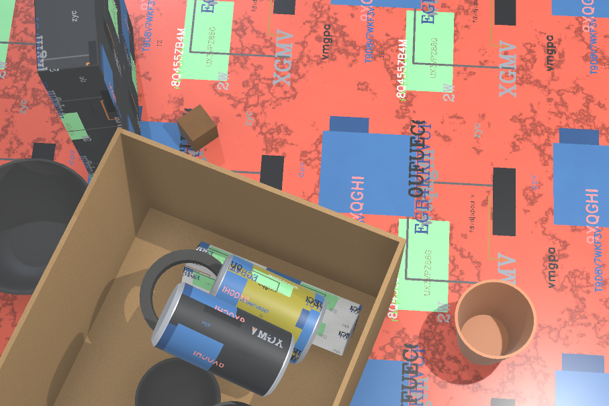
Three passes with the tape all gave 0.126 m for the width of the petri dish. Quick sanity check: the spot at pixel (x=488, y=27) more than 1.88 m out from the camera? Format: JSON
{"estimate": false}
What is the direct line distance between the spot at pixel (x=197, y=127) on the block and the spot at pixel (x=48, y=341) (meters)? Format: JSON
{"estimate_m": 0.314}
